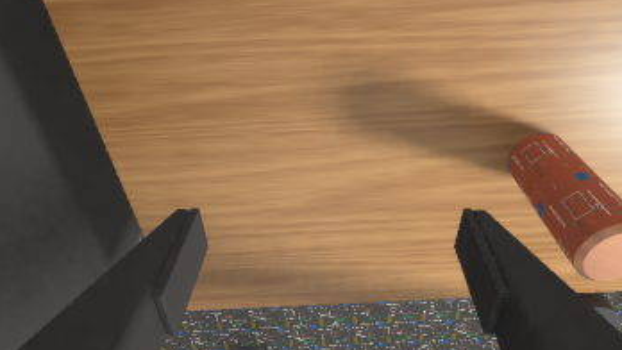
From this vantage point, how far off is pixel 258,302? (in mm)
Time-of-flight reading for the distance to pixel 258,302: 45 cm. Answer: 450
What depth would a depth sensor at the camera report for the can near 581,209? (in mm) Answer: 242
